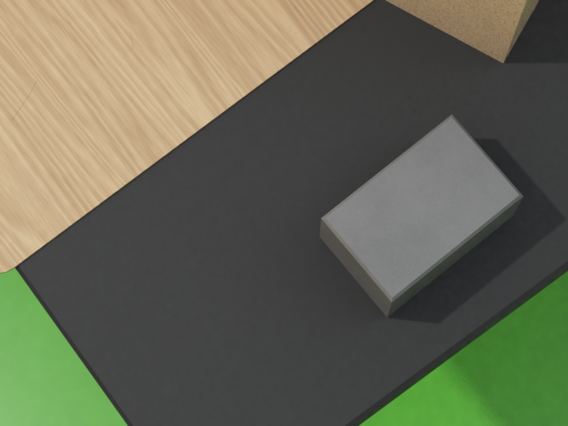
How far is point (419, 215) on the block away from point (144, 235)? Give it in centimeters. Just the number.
13.5

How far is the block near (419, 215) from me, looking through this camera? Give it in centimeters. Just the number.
83.3

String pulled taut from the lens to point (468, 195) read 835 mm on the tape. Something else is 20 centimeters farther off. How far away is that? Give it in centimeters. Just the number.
103.5

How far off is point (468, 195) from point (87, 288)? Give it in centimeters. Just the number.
18.6

